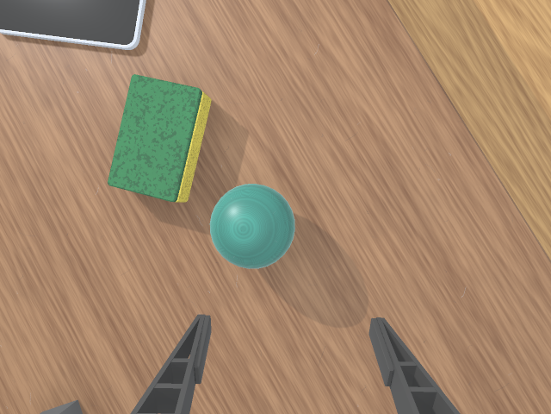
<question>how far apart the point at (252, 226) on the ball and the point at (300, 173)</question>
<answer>It comes to 8.3 centimeters.</answer>
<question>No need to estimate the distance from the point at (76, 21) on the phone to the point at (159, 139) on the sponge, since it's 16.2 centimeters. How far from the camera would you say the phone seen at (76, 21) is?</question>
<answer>38.8 centimeters from the camera.</answer>
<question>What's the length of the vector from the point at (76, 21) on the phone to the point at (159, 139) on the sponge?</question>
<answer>It's 16.2 centimeters, as stated.</answer>
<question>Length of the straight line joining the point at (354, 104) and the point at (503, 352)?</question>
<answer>I get 25.6 centimeters.</answer>
